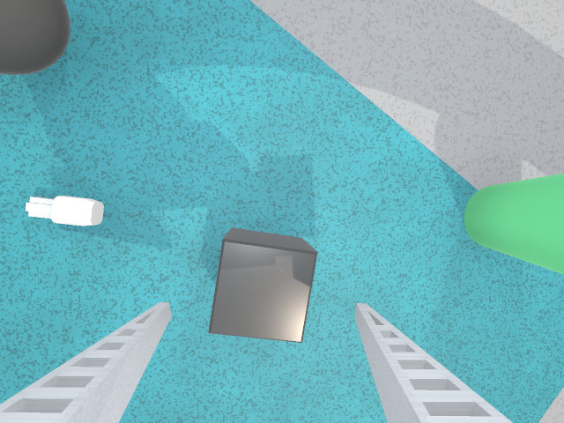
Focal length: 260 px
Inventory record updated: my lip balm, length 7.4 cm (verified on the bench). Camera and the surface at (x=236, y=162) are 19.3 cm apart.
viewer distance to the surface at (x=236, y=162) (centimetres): 19.3
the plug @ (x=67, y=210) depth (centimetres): 16.8
